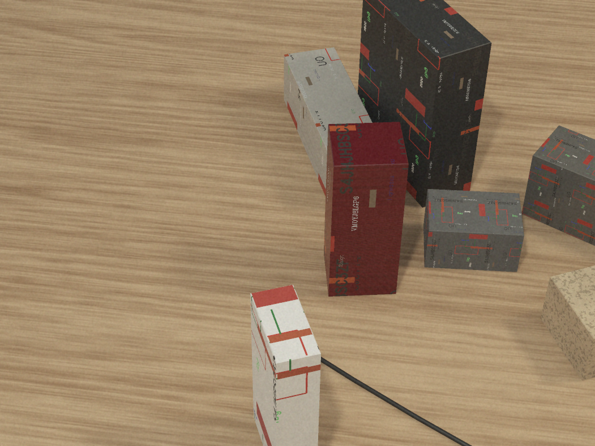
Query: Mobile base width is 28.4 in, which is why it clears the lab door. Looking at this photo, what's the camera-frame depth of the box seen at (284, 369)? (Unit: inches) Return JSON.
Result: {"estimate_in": 37.2}
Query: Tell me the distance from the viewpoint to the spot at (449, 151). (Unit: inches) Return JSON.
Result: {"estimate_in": 50.8}
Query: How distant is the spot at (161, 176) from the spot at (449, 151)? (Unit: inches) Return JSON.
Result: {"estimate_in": 13.5}
